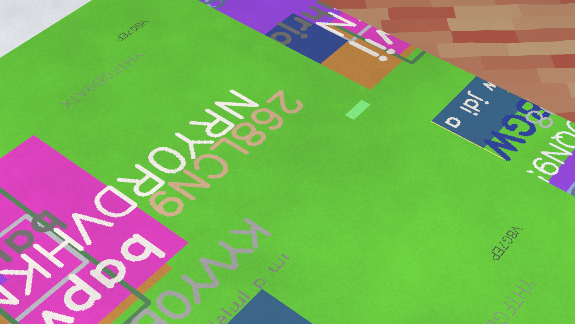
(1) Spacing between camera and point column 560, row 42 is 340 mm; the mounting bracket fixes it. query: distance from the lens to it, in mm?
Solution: 340 mm
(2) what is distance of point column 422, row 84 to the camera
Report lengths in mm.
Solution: 284 mm
